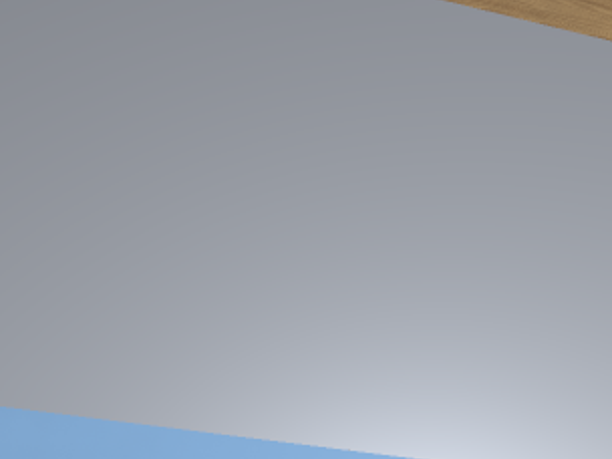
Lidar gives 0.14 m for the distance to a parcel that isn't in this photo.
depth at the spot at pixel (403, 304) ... 0.37 m
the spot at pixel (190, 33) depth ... 0.507 m
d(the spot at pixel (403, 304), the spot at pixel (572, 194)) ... 0.117 m
